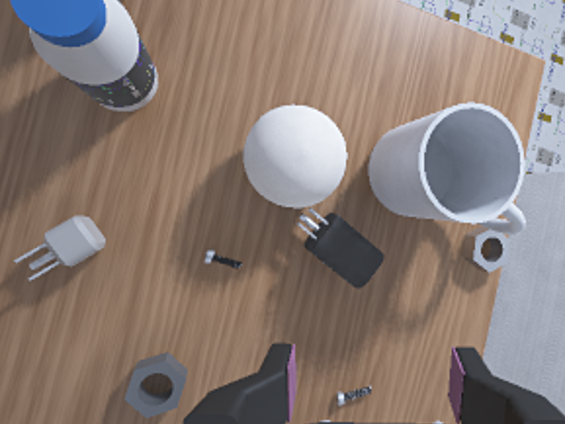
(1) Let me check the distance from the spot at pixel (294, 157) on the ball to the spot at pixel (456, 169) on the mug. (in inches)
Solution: ~5.8 inches
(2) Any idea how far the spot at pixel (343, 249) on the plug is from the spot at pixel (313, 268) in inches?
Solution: ~1.6 inches
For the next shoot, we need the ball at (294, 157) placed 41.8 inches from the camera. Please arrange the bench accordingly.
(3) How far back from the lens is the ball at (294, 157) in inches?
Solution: ~10.1 inches
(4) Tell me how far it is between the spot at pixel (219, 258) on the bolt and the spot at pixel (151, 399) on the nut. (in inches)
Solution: ~3.9 inches
